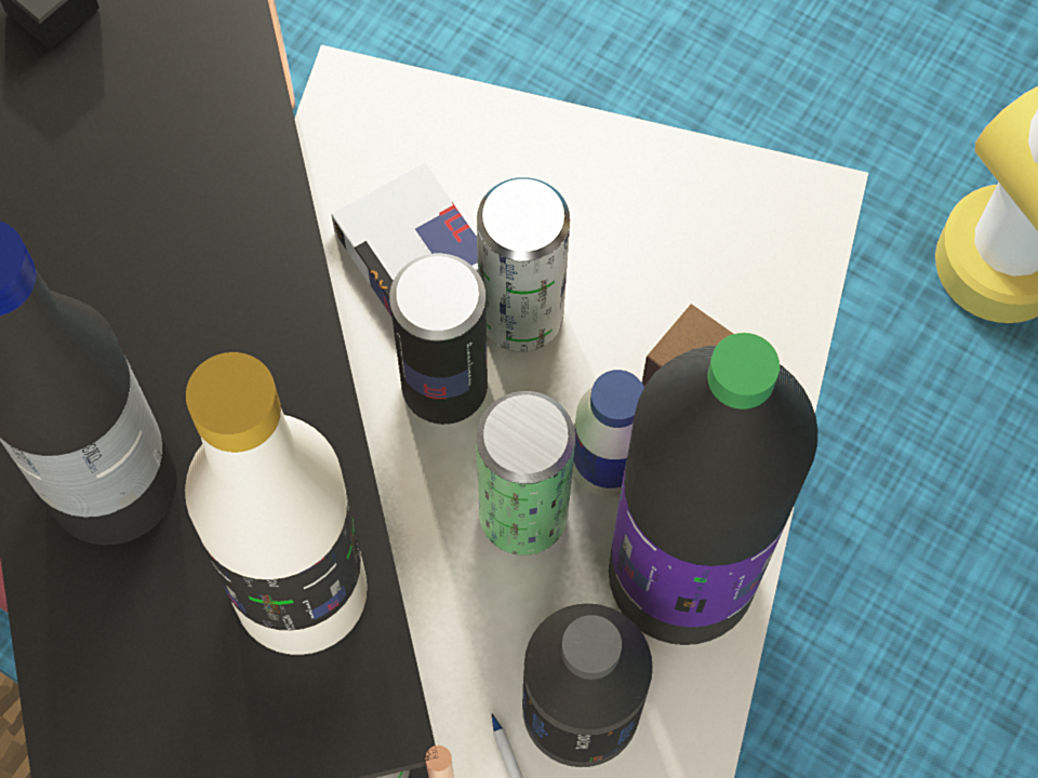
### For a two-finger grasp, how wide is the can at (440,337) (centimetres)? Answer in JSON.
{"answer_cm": 5}

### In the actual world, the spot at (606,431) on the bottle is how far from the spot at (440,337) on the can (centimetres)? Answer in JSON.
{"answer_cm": 11}

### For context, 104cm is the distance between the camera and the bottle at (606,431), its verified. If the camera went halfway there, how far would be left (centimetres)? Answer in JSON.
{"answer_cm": 52}

